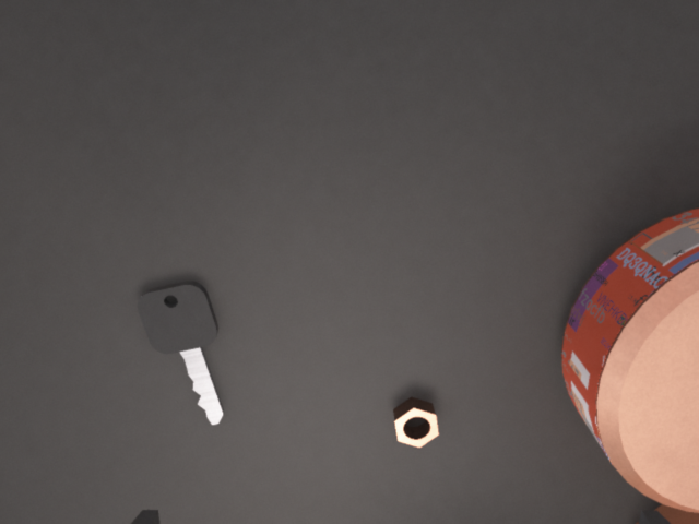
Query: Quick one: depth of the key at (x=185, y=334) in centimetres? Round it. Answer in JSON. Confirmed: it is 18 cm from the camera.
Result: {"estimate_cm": 18}
